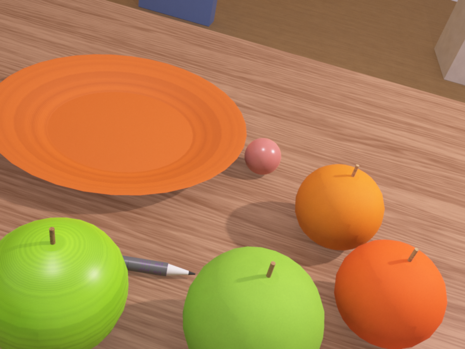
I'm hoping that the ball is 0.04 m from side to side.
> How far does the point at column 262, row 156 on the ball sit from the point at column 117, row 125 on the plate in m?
Approx. 0.14 m.
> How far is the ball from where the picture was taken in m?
Approx. 0.4 m.
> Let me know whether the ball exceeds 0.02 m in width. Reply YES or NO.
YES.
